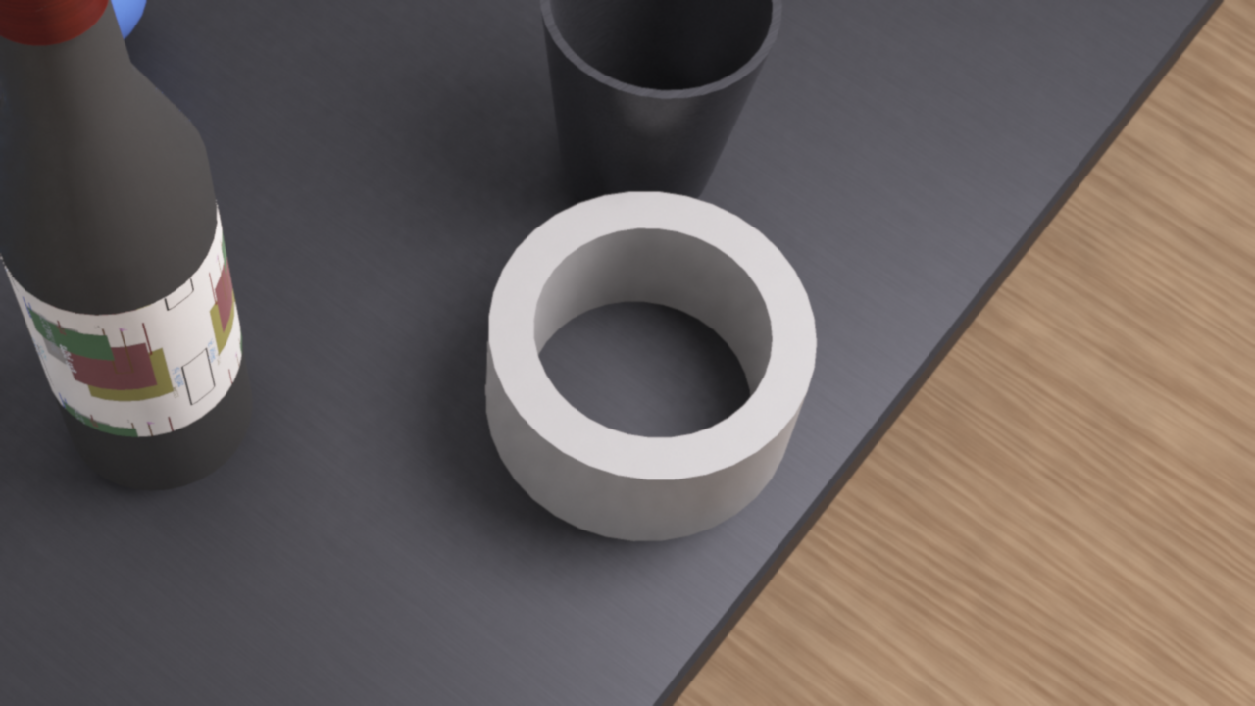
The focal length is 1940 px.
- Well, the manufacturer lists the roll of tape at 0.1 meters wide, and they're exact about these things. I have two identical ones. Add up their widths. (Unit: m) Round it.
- 0.2 meters.
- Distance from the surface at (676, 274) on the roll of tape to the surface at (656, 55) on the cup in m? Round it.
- 0.09 meters.
